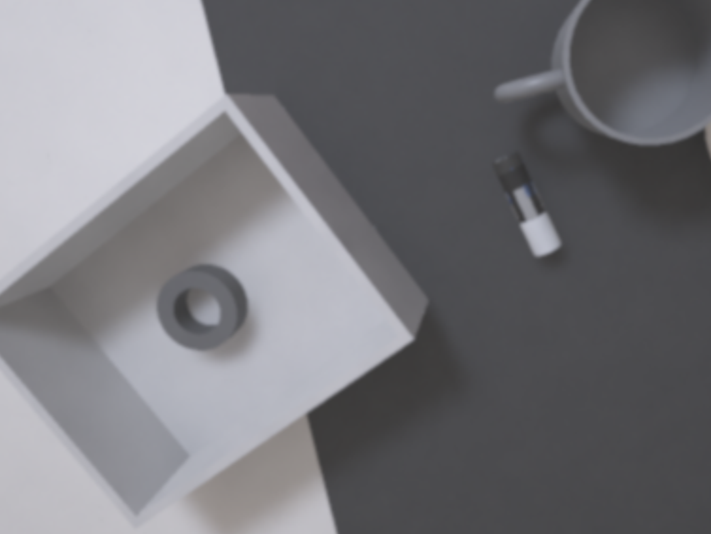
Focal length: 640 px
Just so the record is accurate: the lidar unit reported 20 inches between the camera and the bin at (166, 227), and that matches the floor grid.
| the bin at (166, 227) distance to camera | 20 inches |
